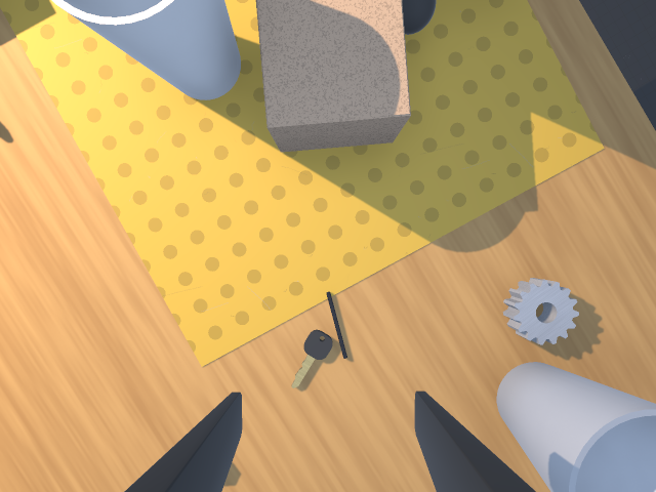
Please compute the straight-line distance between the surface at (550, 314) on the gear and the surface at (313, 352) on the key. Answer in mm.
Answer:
Around 167 millimeters, point to point.
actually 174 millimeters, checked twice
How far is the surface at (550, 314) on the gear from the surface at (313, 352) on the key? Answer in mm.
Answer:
I get 174 millimeters.
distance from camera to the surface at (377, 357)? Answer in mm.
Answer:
243 millimeters.
